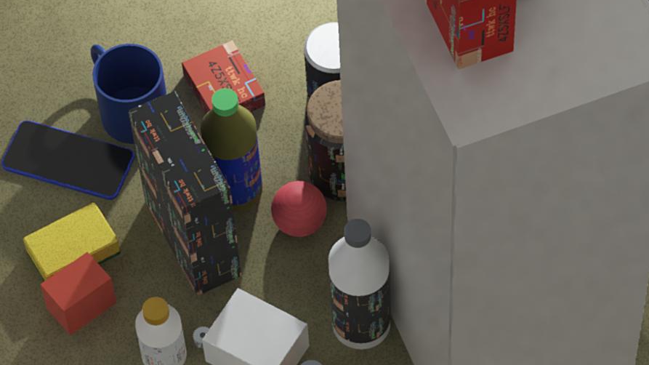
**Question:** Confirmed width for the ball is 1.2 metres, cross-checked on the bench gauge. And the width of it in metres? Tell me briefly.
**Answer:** Roughly 0.06 metres. The 1.2 metres figure must have the wrong number or unit.

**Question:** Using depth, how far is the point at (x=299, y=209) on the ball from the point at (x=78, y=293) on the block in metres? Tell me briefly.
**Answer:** Roughly 0.28 metres.

